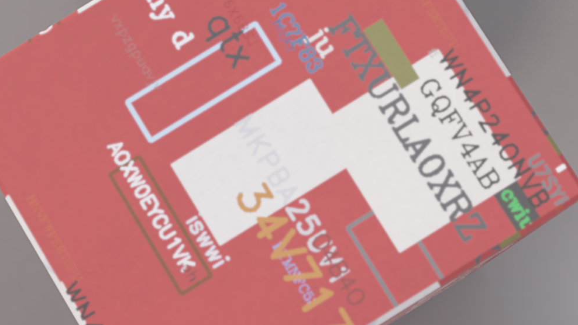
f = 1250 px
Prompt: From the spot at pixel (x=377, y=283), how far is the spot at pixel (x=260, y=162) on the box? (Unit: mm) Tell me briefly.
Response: 24 mm or so.

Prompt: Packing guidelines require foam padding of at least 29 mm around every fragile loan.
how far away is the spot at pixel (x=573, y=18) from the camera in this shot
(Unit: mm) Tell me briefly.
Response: Close to 369 mm.

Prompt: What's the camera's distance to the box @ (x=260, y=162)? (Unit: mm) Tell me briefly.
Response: 180 mm or so.

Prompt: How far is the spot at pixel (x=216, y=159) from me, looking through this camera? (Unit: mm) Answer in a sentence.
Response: That's 180 mm.

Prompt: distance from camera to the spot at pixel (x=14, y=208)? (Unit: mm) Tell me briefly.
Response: Maybe 182 mm.

